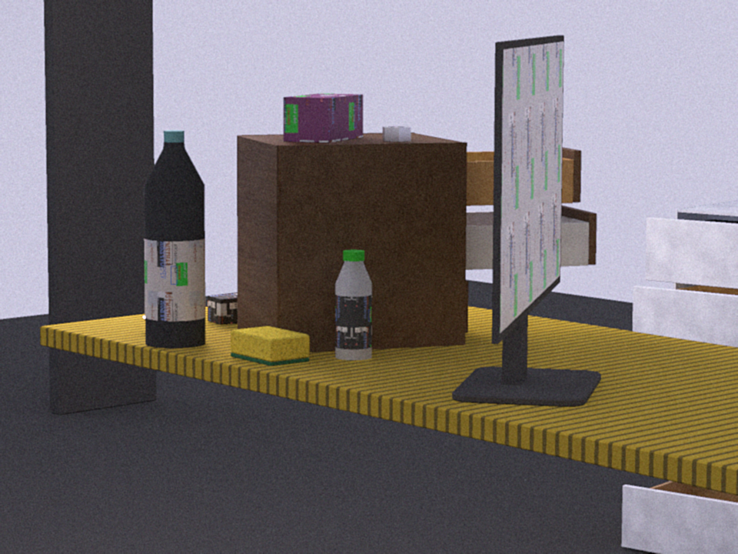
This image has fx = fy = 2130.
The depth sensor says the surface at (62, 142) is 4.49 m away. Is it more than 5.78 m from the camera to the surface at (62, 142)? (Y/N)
N

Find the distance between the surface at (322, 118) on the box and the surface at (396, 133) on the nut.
I get 0.08 m.

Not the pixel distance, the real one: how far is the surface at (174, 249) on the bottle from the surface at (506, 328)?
It comes to 0.51 m.

